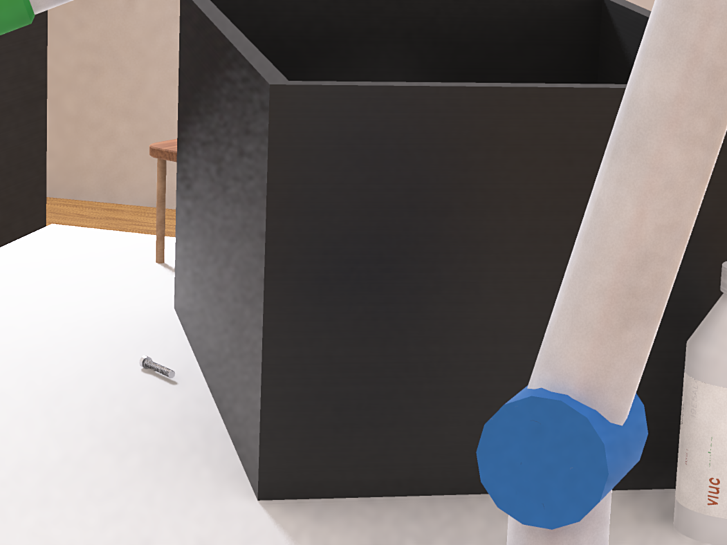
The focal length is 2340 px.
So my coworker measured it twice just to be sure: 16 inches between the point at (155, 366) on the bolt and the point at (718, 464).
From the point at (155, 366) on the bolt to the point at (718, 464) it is 16 inches.
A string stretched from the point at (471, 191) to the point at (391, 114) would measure 2.3 inches.
